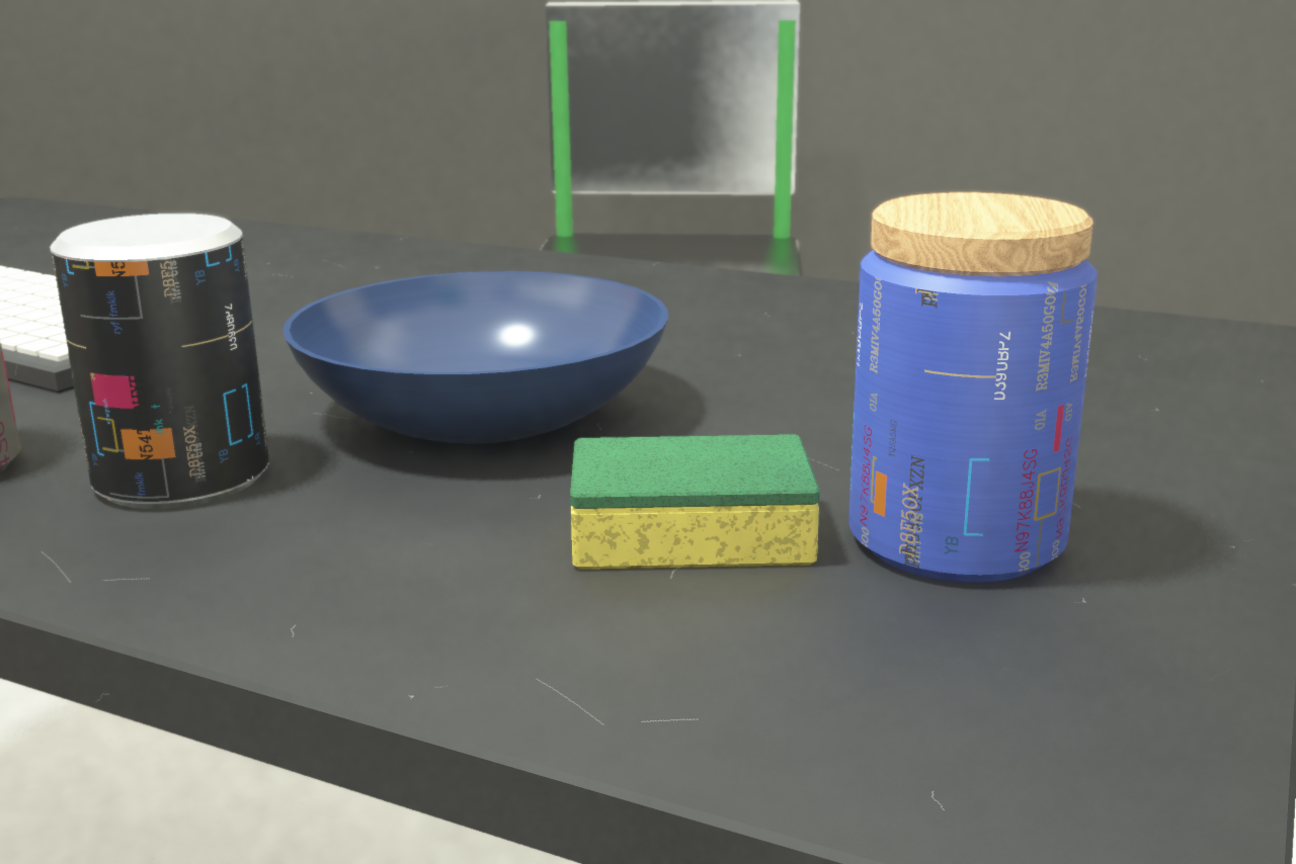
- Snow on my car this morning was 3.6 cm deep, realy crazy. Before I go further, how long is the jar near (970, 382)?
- 14.1 cm
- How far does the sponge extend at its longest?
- 9 cm
